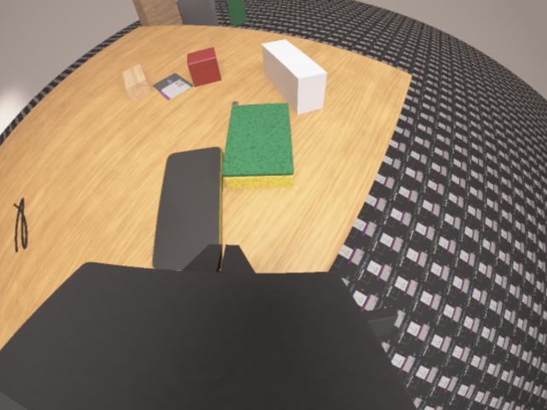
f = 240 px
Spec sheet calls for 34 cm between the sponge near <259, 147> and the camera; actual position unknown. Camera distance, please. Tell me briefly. Estimated at 25.7 cm.
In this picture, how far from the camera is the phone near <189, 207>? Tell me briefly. About 24.9 cm.
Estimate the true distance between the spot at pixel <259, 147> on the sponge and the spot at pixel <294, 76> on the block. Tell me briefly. They're about 11.1 cm apart.
